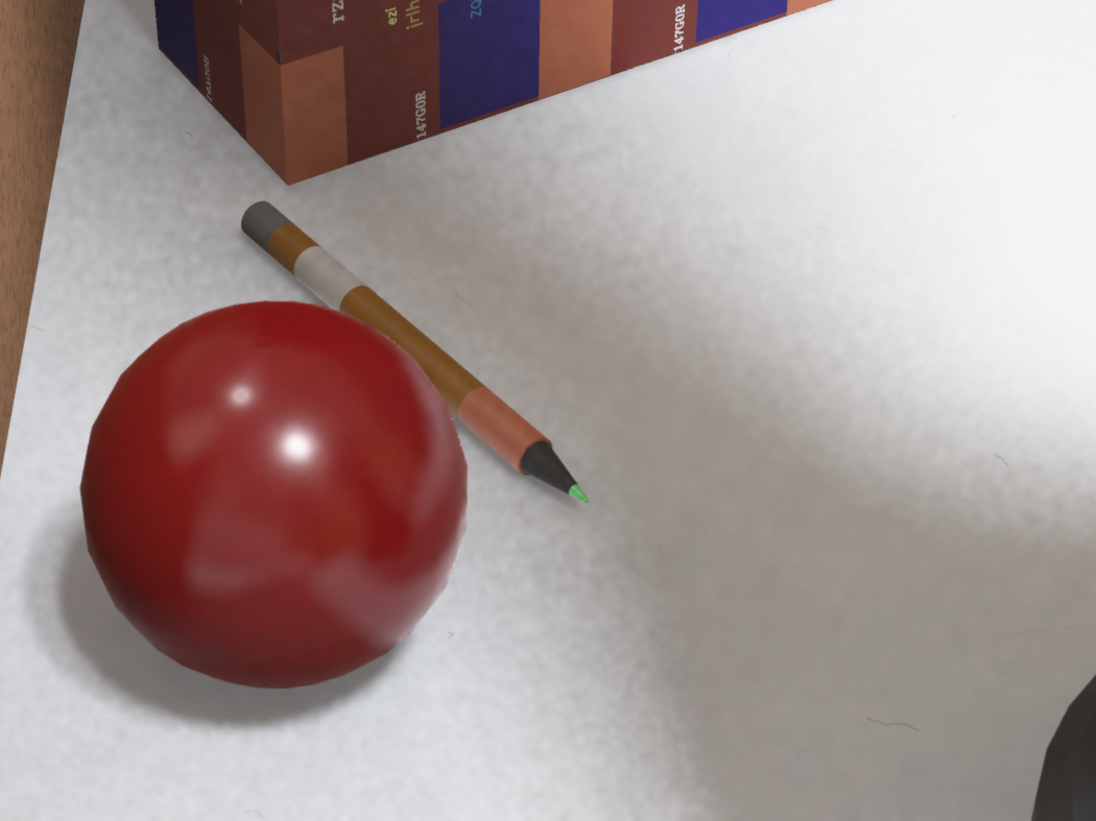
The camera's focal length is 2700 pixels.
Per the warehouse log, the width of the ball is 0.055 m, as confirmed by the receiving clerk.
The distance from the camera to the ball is 0.367 m.
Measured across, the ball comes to 0.055 m.
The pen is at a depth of 0.452 m.
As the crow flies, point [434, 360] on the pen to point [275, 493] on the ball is 0.091 m.
